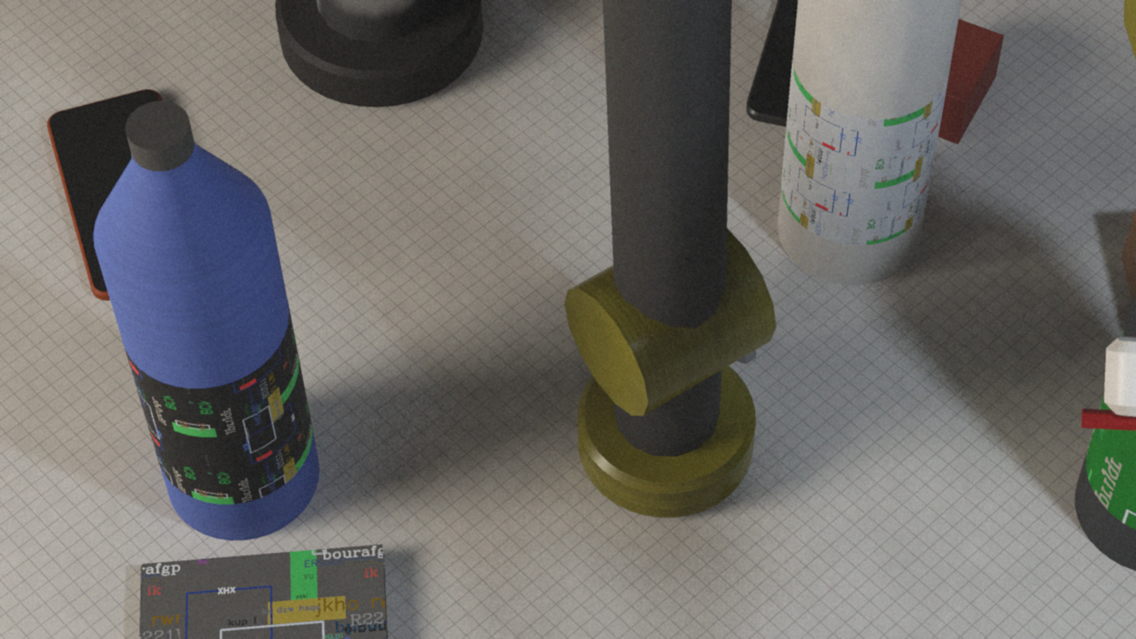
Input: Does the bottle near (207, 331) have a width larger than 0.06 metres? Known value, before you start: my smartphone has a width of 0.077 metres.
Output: yep
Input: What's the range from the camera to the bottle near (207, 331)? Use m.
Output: 1.16 metres
